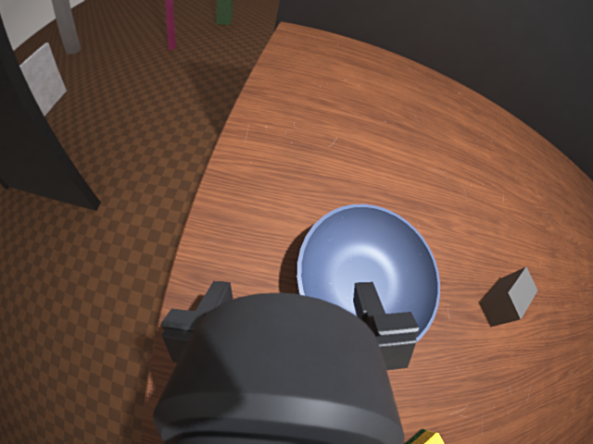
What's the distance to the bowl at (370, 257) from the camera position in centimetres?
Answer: about 23.7 cm
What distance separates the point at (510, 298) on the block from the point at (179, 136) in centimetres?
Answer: about 149.3 cm
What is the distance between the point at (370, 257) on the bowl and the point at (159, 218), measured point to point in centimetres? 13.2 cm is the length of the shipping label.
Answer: about 107.2 cm
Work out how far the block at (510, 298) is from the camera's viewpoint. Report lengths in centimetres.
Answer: about 20.1 cm
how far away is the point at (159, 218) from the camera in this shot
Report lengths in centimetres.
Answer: about 106.7 cm
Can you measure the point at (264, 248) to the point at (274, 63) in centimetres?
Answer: about 30.9 cm
